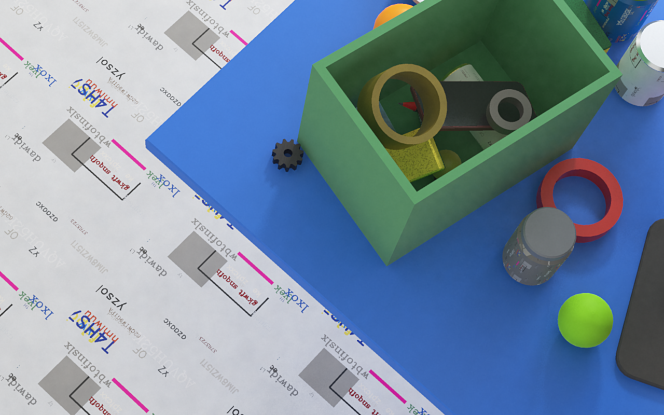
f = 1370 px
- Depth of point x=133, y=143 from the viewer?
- I'd estimate 7.9 ft.
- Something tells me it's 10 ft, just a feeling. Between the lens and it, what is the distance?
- It's 7.9 ft away.
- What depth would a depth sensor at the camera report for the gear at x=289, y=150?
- 5.7 ft from the camera.
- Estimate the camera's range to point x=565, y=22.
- 5.3 ft from the camera.
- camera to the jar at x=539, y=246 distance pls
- Somewhere near 5.3 ft.
